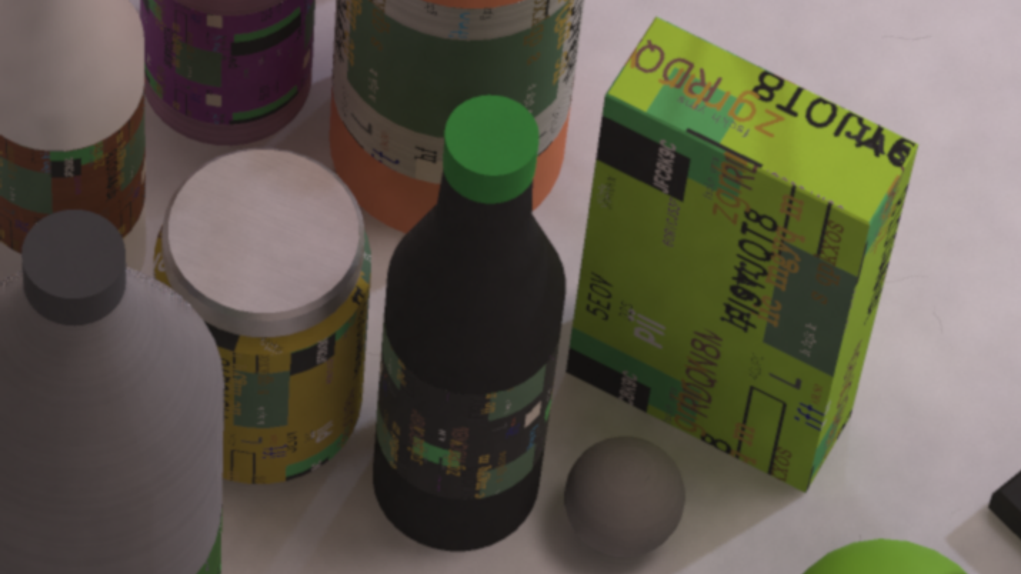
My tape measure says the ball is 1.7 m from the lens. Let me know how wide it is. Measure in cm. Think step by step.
Depth = 170.0 cm (given)
Endpoints: (564, 496), (684, 496)
Apparent span = 684 - 564 = 120 px
Focal length ≈ 4800 px
True span = depth × apparent span / focal length = 170.0 × 120 / 4800 = 4.2 cm
